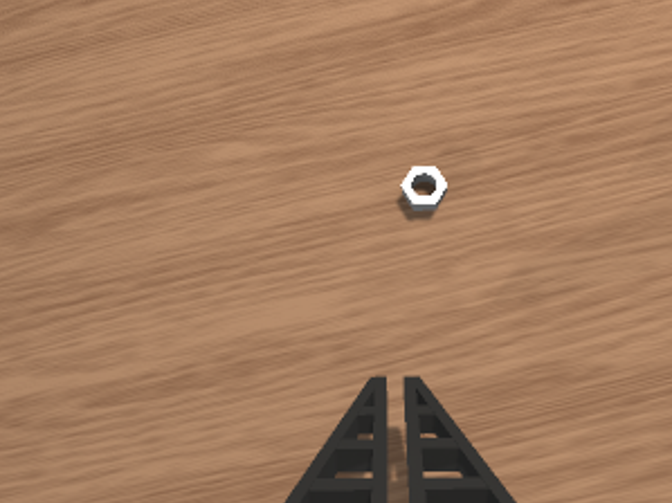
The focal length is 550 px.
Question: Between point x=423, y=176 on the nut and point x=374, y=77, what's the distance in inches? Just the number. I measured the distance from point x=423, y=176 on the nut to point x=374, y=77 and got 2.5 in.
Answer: 2.5

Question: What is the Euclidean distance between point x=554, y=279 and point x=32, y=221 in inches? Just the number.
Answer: 9.7

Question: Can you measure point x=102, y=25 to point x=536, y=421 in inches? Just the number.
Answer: 11.8

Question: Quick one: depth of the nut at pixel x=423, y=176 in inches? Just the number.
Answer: 9.8

